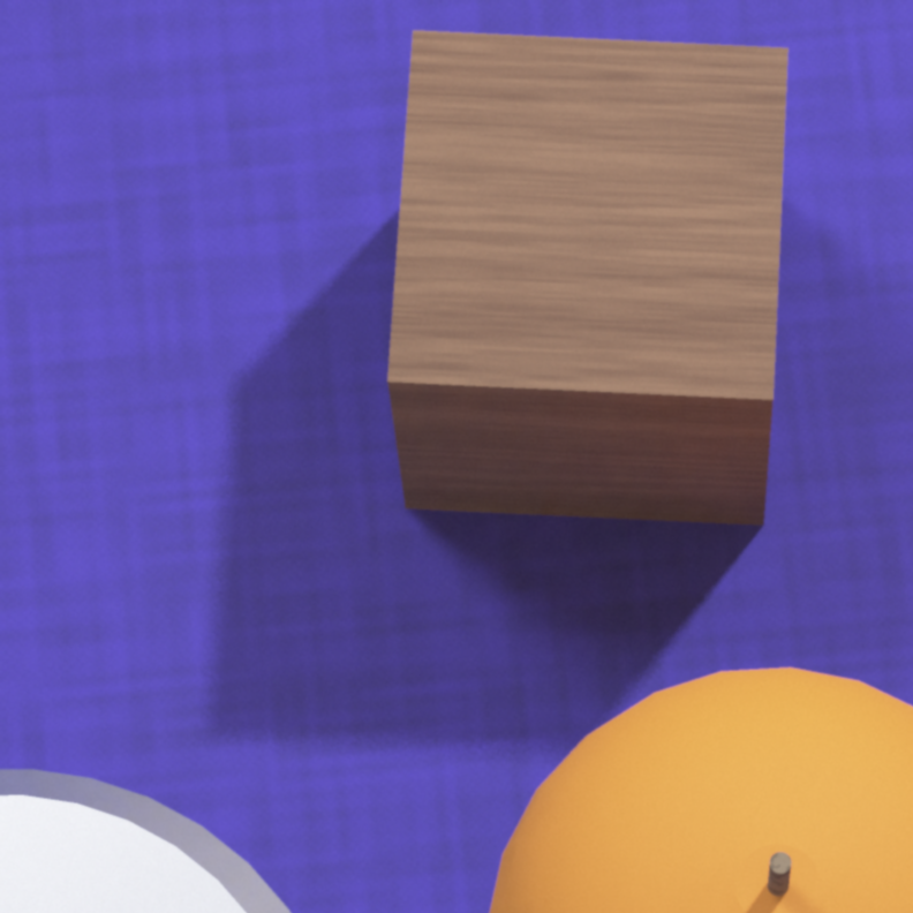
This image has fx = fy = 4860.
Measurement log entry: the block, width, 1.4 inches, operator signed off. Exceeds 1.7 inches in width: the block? nope
